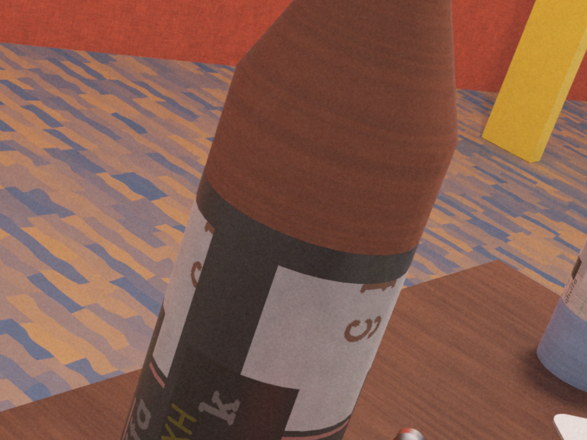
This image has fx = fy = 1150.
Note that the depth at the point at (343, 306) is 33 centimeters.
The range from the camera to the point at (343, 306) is 33 centimeters.
